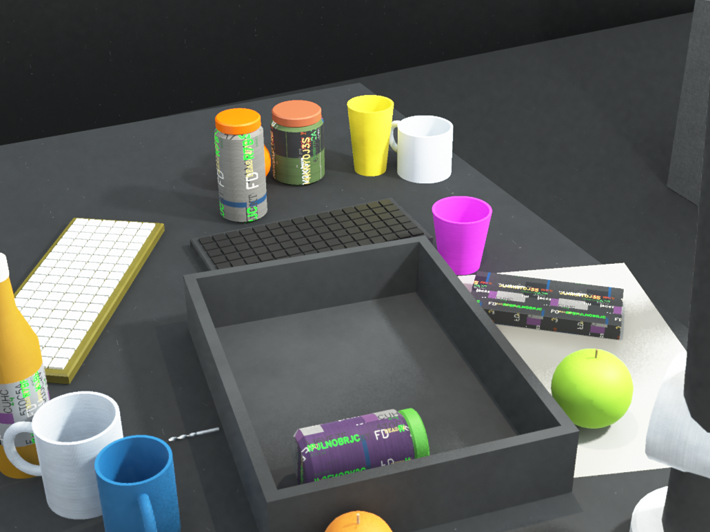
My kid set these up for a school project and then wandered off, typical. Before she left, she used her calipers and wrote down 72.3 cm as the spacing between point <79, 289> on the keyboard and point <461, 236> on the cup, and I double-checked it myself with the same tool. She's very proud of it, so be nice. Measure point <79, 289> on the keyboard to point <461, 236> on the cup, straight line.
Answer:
72.3 cm
